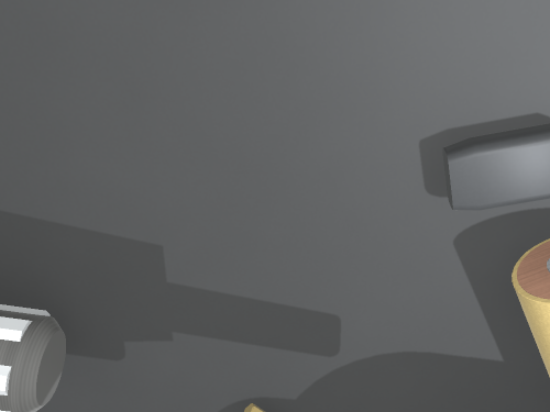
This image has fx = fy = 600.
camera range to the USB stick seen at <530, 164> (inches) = 5
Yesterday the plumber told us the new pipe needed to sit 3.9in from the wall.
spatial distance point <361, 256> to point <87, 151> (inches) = 2.7
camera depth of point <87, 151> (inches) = 5.6
